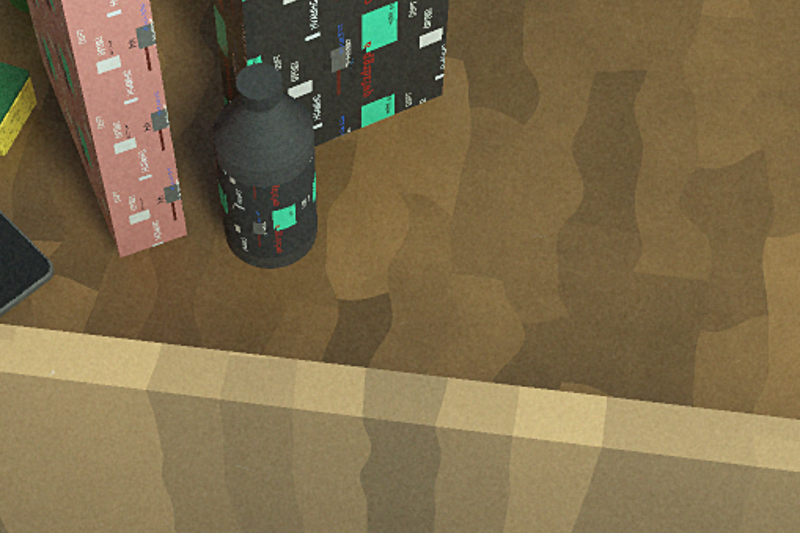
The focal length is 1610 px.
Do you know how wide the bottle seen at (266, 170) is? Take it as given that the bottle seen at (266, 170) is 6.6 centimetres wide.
6.6 centimetres
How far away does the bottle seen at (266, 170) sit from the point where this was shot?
about 107.4 centimetres
